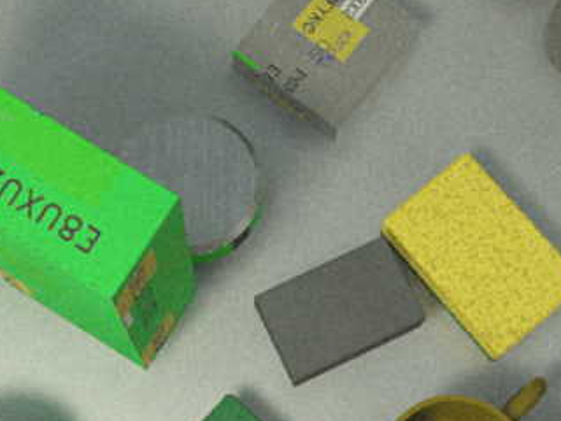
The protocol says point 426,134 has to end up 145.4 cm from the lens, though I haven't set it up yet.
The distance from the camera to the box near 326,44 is 83.5 cm.
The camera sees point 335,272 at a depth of 79.8 cm.
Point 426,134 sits 85.2 cm from the camera.
